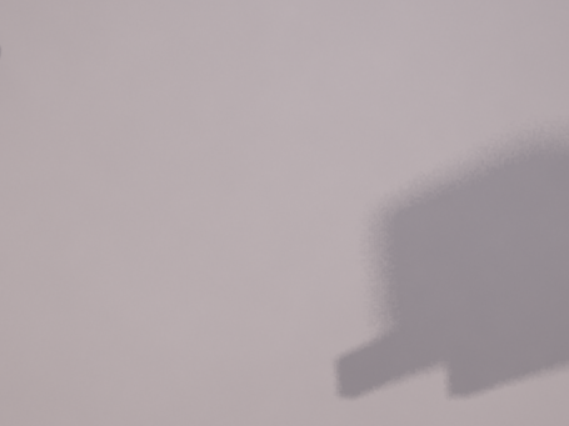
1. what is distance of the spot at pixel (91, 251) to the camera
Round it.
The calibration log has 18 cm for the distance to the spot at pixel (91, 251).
18 cm.
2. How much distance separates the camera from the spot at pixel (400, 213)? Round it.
About 17 cm.
